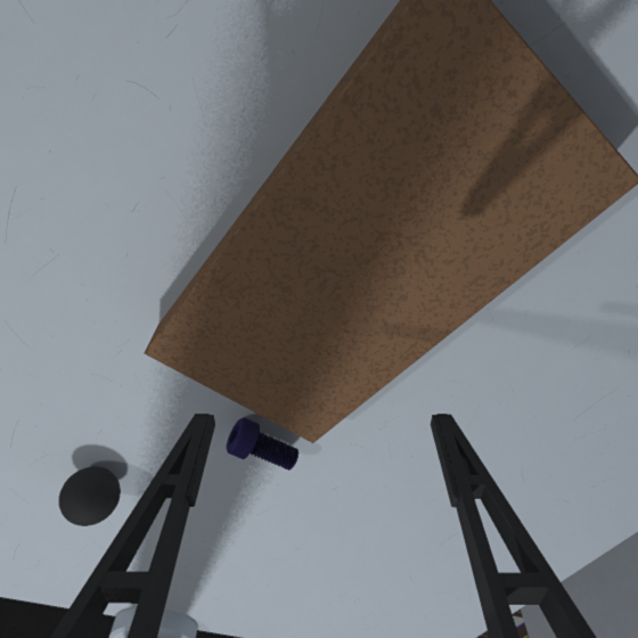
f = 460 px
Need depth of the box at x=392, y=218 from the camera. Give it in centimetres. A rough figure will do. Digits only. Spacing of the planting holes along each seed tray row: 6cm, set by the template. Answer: 19
